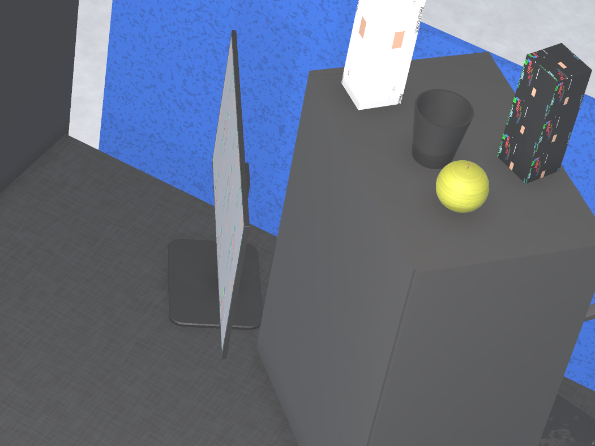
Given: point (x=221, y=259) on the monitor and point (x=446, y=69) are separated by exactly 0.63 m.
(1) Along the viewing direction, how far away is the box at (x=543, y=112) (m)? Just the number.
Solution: 2.82
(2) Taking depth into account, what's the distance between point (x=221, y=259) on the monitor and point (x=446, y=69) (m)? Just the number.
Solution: 0.63
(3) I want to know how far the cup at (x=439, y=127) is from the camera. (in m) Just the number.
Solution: 2.83
